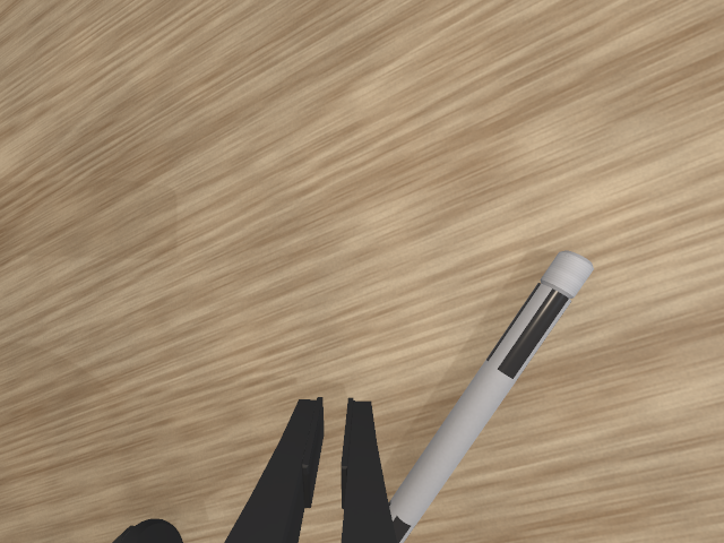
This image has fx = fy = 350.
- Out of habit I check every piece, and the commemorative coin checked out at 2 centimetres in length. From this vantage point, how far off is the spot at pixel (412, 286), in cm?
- 10.5 centimetres
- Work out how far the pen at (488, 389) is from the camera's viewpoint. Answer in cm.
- 9 centimetres
